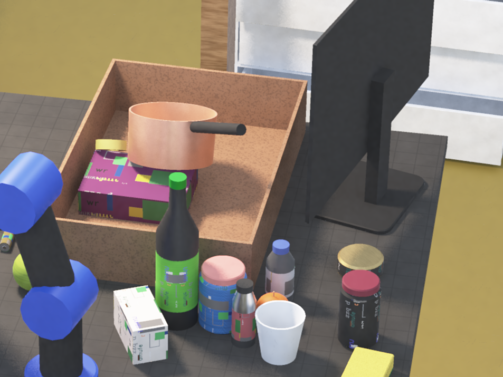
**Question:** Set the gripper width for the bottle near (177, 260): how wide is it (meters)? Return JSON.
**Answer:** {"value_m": 0.07}

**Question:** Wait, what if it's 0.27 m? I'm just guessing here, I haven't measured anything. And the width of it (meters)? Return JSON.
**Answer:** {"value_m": 0.07}

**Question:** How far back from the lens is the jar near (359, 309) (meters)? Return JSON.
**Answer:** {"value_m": 4.15}

